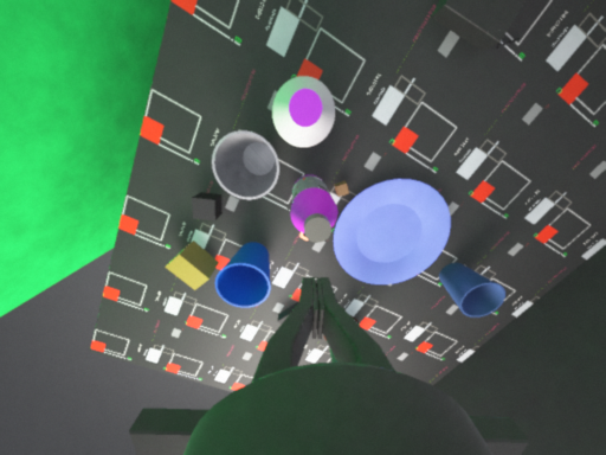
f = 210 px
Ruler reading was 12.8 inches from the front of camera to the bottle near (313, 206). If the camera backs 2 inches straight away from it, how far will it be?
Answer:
Going by the figure you gave, it's 14.8 inches.
